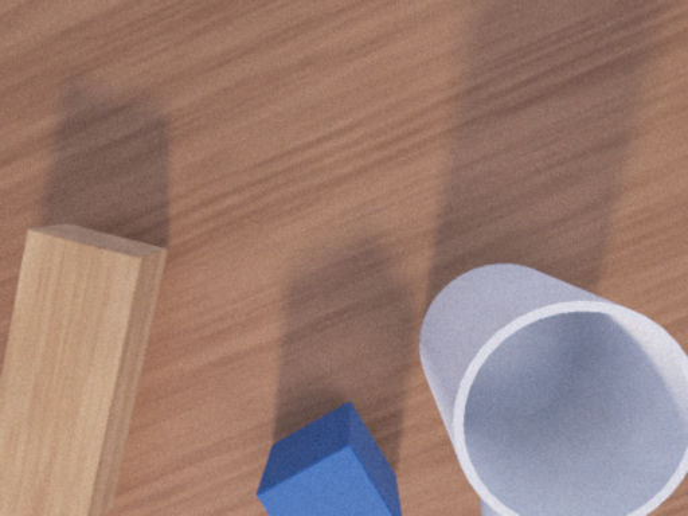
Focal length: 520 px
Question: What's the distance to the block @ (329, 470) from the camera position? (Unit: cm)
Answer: 20.3

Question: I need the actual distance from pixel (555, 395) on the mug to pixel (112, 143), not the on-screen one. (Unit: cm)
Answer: 23

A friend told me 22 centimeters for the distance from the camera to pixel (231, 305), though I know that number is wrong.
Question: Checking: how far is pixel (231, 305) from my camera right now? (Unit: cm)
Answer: 24

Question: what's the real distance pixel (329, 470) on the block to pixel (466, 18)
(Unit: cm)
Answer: 19.5

